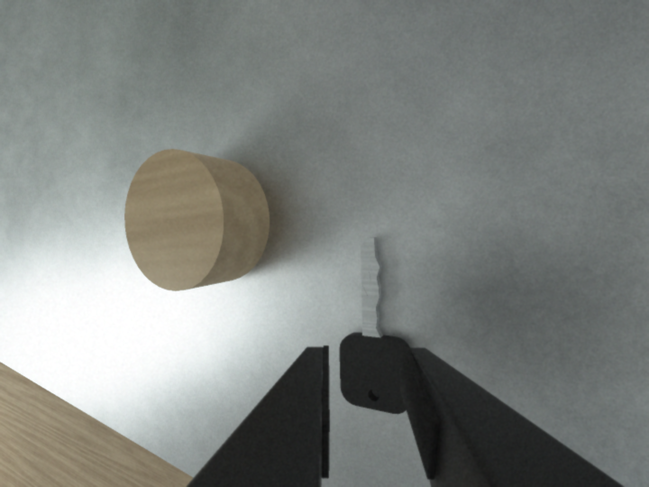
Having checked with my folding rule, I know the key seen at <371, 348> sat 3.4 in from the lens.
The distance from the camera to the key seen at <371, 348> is 3.4 in.
